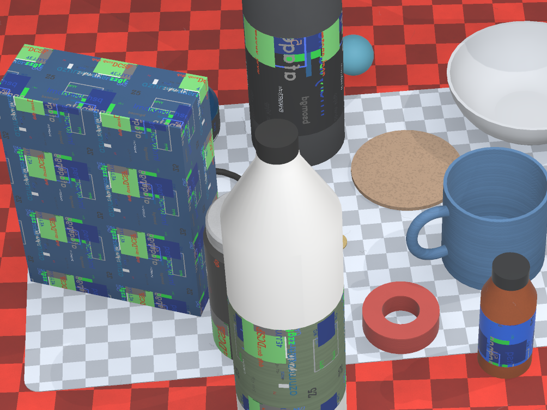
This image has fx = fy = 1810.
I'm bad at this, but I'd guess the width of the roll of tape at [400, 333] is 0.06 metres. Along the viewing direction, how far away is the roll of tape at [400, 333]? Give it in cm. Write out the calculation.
True size ≈ 6.4 cm
Opposite edges: (362, 317), (439, 317)
Size in the image = 439 - 362 = 77 px
Distance from the camera = focal length × true size / size in the image = 1810 × 6.4 / 77 = 150.4 cm
